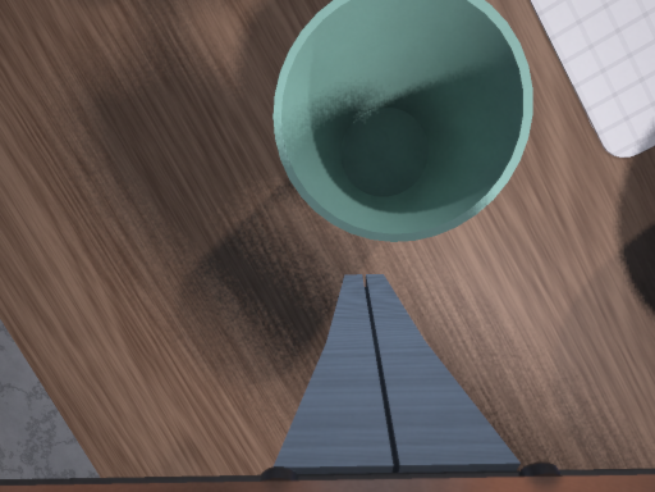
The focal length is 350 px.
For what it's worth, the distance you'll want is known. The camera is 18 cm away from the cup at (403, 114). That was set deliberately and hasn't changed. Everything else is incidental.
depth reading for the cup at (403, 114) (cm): 18
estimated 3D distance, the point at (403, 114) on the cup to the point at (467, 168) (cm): 6.9
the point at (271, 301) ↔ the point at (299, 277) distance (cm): 2.3
